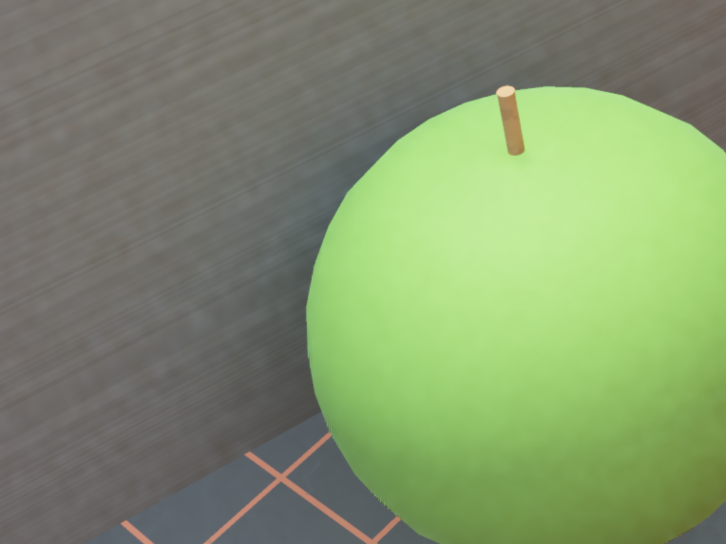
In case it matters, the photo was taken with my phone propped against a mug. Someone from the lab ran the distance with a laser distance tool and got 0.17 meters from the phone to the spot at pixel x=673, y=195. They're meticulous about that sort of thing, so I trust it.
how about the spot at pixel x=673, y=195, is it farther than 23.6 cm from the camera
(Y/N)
N
